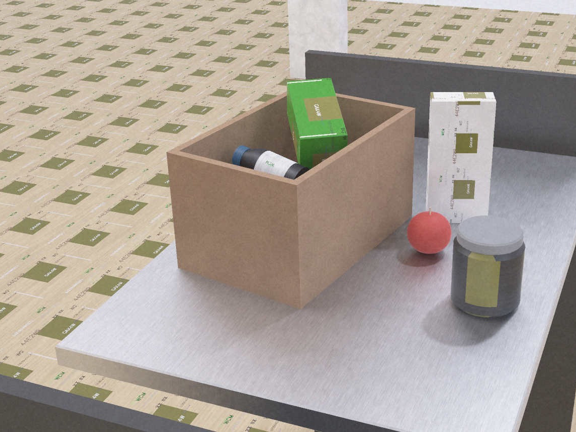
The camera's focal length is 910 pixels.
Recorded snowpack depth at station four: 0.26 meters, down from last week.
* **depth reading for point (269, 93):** 4.22 meters
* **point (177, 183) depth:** 1.17 meters
